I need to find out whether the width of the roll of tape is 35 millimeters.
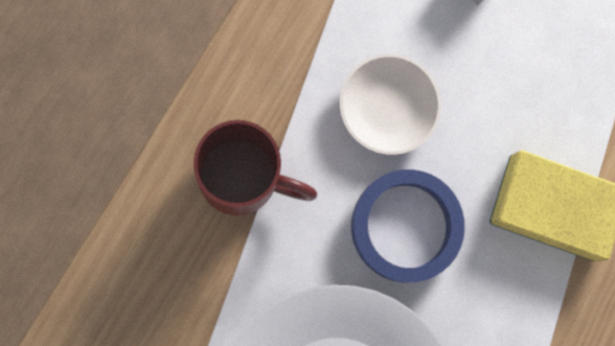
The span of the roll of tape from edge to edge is 103 millimeters.
